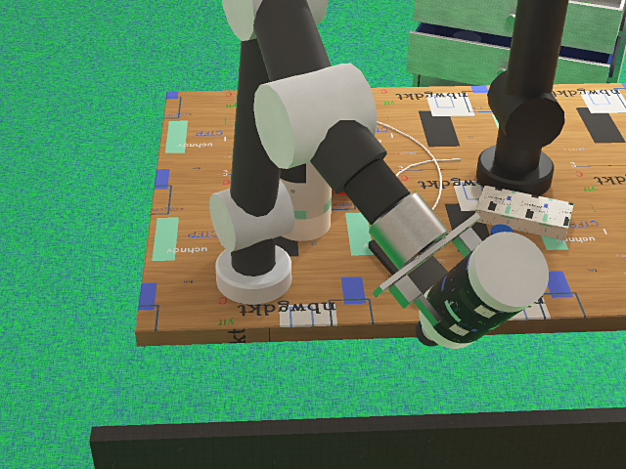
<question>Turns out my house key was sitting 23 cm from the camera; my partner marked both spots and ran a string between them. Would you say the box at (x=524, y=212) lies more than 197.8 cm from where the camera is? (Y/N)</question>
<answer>N.</answer>
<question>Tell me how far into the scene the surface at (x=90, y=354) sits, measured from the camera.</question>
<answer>243.4 cm.</answer>
